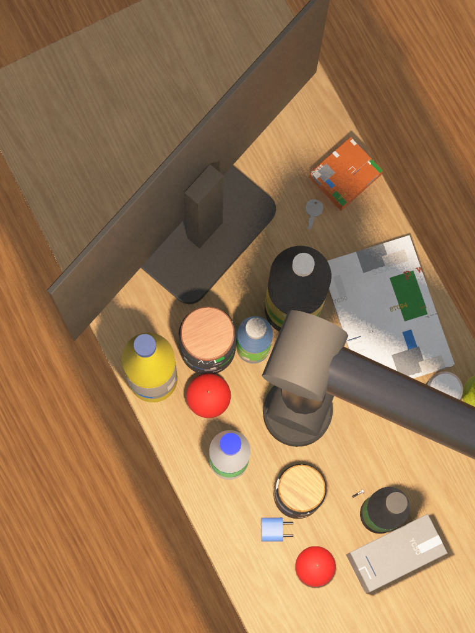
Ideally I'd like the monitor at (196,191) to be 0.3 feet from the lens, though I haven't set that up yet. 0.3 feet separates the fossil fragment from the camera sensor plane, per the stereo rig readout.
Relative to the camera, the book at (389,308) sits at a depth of 8.1 feet.
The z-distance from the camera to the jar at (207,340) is 7.7 feet.
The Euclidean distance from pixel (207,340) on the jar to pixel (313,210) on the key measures 1 foot.
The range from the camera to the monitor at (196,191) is 7.3 feet.
